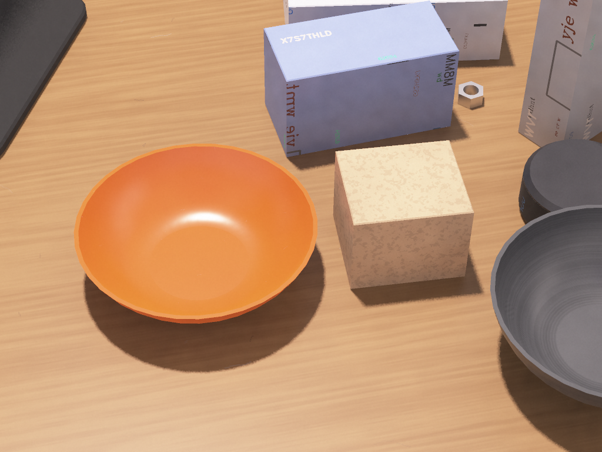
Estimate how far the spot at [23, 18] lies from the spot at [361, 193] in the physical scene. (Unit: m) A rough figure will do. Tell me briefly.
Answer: They're about 0.38 metres apart.
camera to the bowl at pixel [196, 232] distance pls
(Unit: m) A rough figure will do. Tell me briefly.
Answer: Depth: 0.91 metres.
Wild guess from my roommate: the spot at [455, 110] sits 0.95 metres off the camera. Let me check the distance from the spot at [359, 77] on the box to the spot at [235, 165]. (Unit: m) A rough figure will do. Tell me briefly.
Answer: approx 0.11 metres
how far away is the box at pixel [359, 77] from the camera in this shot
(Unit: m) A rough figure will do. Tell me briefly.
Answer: 0.93 metres from the camera.
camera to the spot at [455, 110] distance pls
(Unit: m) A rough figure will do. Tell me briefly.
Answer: I'd estimate 1.01 metres.
